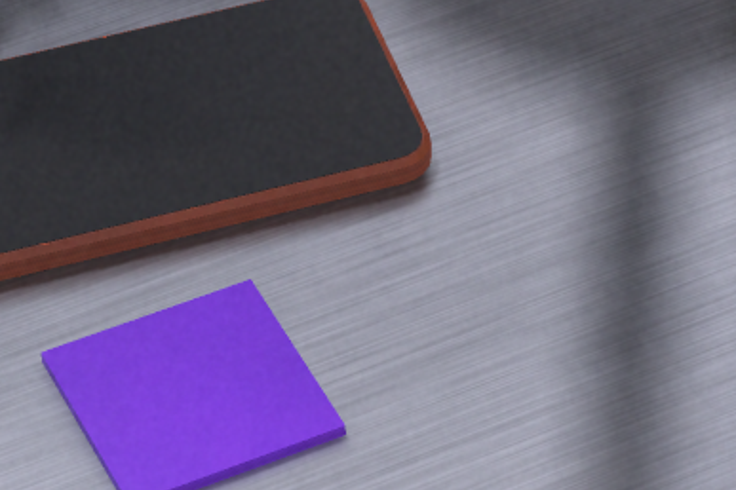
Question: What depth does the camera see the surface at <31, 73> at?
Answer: approximately 104 cm

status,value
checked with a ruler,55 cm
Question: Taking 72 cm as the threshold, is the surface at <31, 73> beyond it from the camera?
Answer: no

